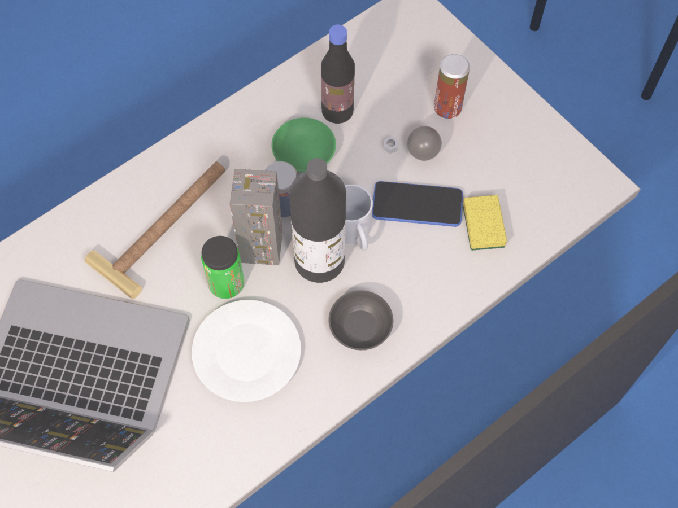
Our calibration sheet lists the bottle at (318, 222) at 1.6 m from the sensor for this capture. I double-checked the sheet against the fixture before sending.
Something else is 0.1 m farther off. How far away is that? Going by the figure you gave, it's 1.7 m.
